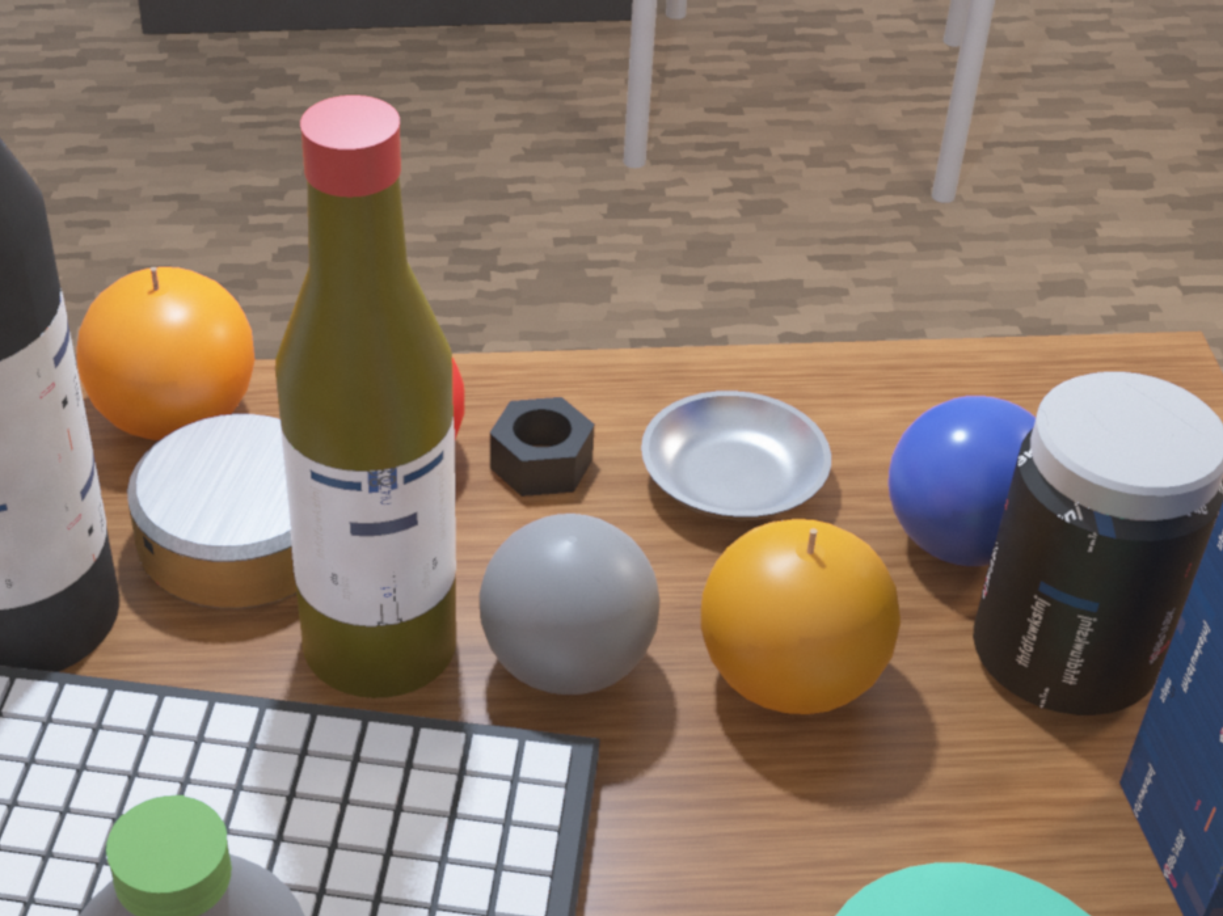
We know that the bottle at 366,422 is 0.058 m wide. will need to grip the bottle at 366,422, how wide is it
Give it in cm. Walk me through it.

Actual size ≈ 5.8 cm (from the question)
No estimate is needed, so the answer is 5.8 cm.
